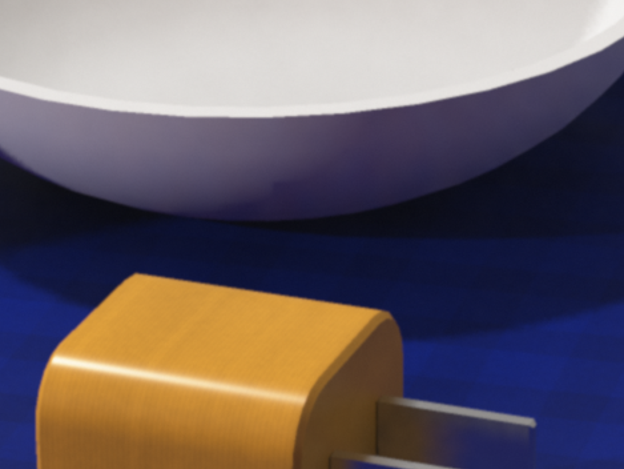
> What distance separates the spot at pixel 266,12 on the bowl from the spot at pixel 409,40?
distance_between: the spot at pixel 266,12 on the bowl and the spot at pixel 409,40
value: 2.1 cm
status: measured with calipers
2.1 cm
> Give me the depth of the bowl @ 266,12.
59.8 cm
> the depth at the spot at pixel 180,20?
59.5 cm
